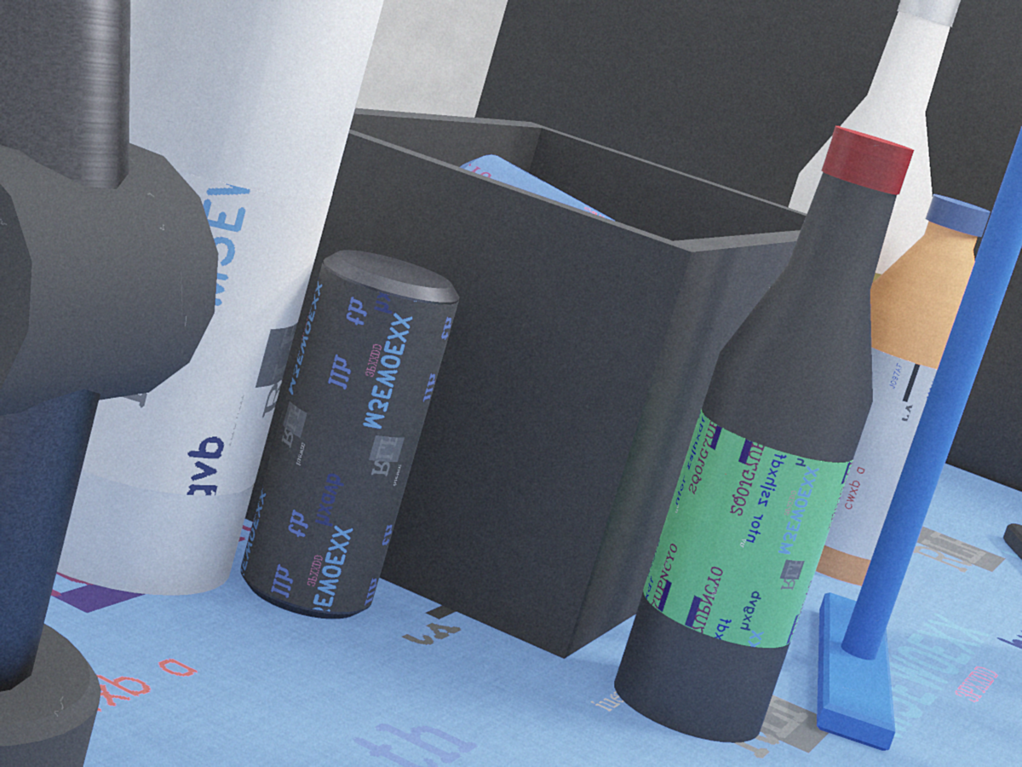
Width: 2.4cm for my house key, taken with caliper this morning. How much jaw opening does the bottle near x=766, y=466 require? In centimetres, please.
6cm.
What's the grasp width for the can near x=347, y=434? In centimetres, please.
5cm.
